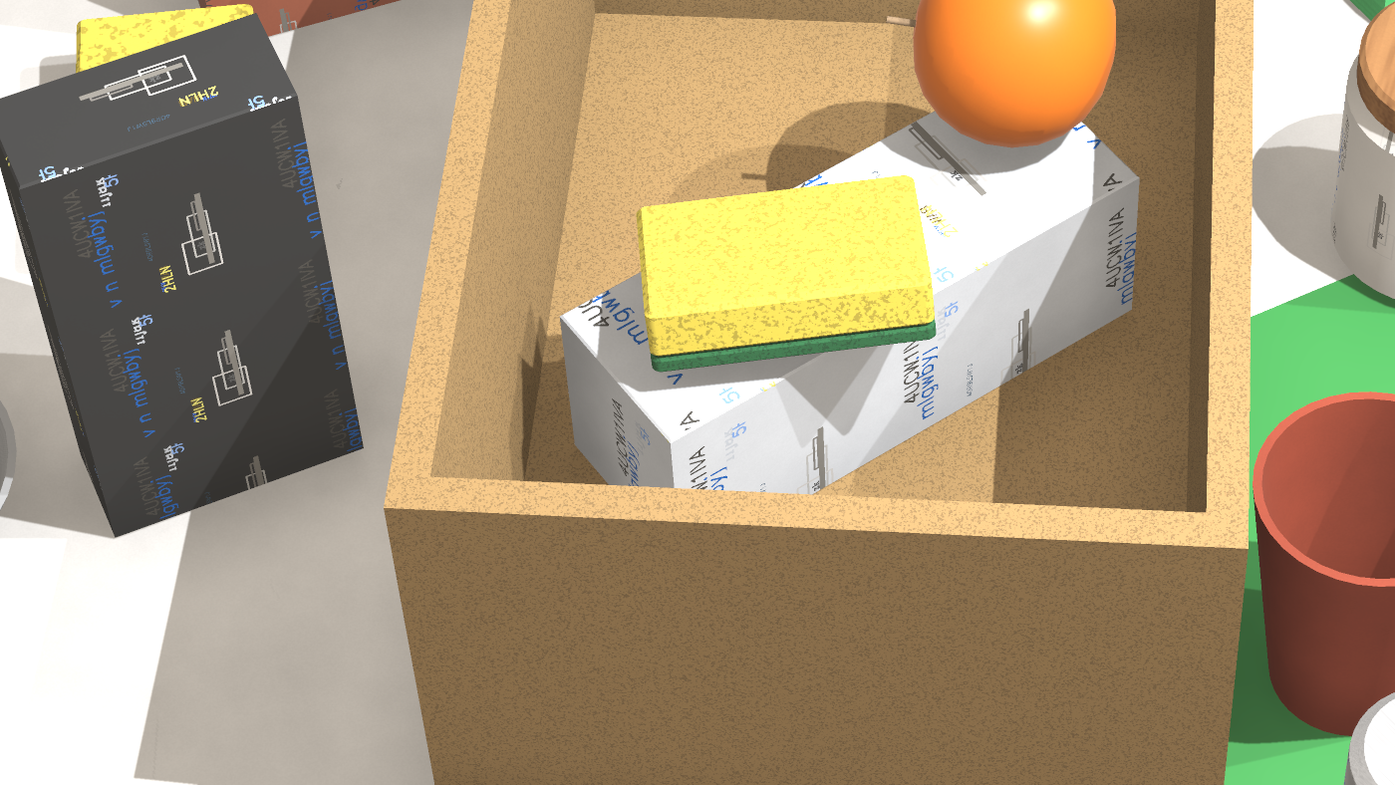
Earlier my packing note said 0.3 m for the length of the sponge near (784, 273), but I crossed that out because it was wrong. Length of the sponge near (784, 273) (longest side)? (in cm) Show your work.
Distance from the camera ≈ 132.2 cm
Endpoints: (642, 290), (926, 256)
Apparent span = √((926 − 642)² + (290 − 256)²) = 286 px
Focal length ≈ 3960 px
Real span = distance from the camera × apparent span / focal length = 132.2 × 286 / 3960 = 9.5 cm
